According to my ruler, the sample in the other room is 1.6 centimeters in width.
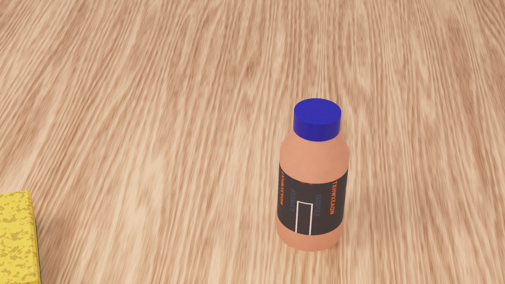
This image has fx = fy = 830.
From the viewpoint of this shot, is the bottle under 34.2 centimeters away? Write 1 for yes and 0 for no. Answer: 0
